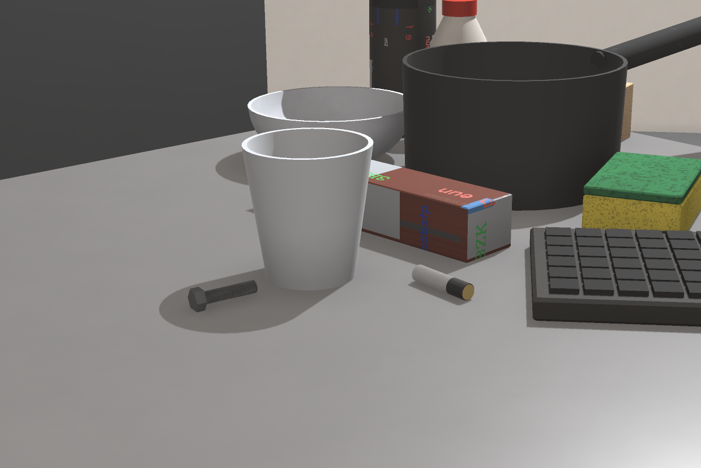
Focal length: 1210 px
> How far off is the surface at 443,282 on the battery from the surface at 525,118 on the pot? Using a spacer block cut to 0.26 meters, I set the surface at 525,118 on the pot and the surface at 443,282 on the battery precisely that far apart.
0.26 meters
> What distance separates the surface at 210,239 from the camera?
1.136 meters
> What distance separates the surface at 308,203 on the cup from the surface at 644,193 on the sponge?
0.321 meters
